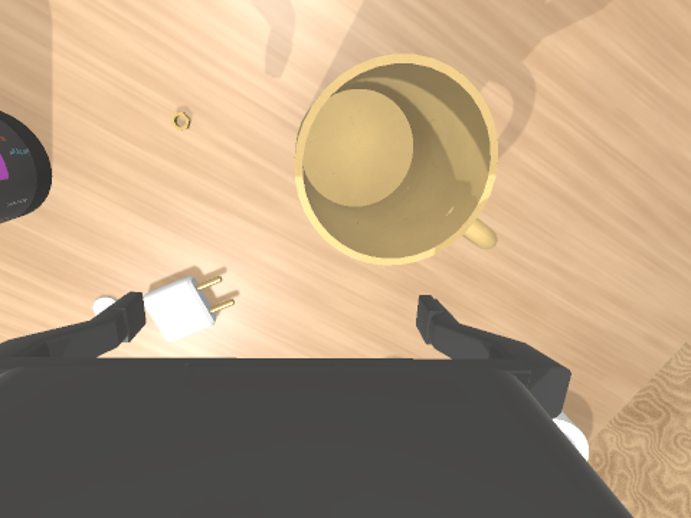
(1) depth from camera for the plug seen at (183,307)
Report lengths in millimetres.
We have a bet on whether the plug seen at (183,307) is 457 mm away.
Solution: Roughly 257 mm.
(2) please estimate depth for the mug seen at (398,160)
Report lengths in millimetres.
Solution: Roughly 252 mm from the viewpoint.
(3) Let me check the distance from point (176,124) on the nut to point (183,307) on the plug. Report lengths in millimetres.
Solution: I'd say 118 mm.
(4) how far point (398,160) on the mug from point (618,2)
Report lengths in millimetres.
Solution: It comes to 159 mm.
